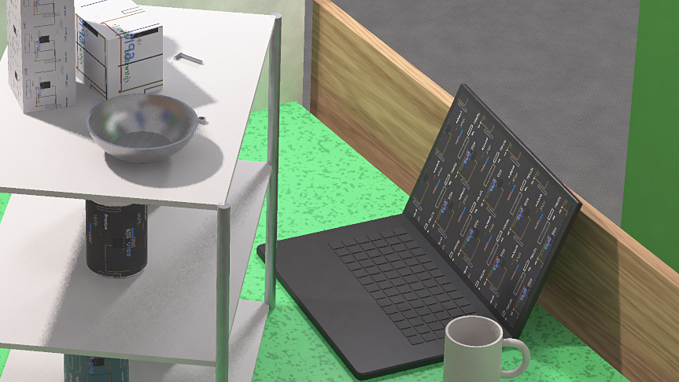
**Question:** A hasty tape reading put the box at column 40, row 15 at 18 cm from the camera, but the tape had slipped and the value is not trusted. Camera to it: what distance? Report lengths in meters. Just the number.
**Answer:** 3.7

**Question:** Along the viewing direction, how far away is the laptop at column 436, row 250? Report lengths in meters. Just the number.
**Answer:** 4.31

